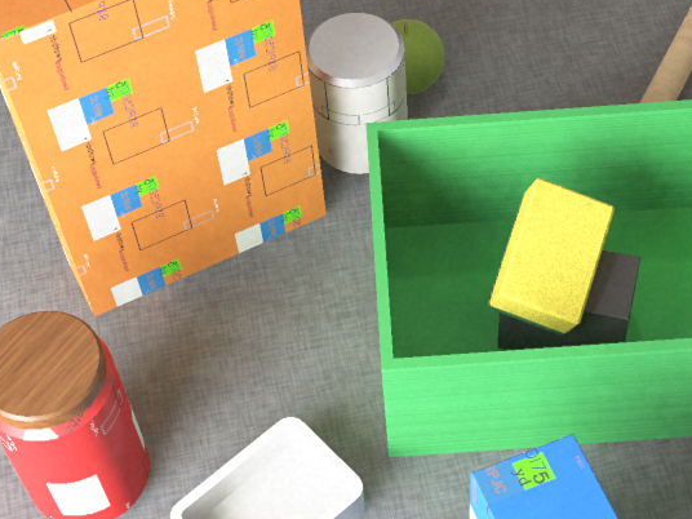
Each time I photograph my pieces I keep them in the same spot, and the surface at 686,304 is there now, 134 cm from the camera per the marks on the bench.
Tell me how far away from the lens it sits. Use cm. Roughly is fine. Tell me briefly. No need to estimate: it's 134 cm.
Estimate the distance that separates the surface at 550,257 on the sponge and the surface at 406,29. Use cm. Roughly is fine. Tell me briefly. Straight line: 34 cm.
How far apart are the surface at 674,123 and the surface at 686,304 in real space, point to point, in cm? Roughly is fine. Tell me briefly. 17 cm
